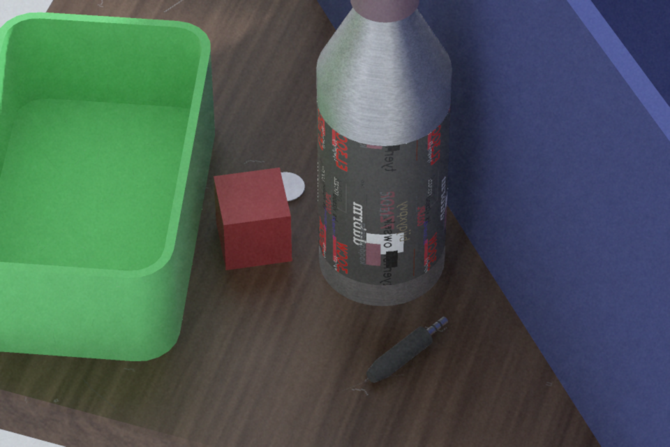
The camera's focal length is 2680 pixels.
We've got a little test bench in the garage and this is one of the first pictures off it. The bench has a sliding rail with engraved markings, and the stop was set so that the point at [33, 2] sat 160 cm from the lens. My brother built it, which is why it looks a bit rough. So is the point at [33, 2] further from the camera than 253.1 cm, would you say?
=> no
